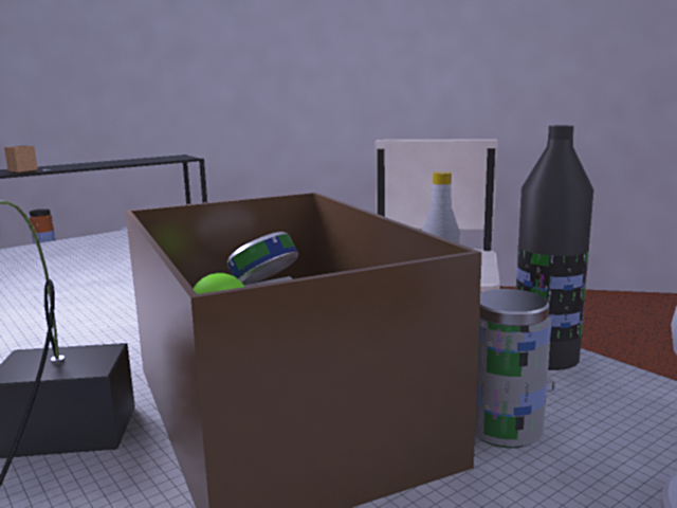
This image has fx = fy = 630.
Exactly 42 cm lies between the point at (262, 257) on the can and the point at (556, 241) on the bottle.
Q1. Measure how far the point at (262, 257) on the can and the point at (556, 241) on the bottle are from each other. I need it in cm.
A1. 42 centimeters

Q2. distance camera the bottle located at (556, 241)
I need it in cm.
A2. 90.7 centimeters

